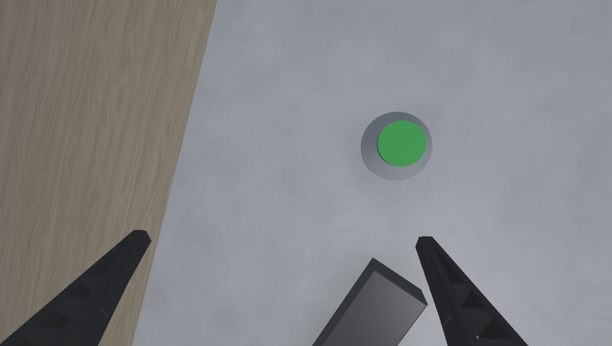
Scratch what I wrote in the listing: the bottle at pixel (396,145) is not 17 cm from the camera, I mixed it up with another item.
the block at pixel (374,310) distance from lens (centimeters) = 26.7
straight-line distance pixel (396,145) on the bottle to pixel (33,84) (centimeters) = 179.5
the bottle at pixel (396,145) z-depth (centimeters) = 18.6
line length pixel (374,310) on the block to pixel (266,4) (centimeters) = 33.2
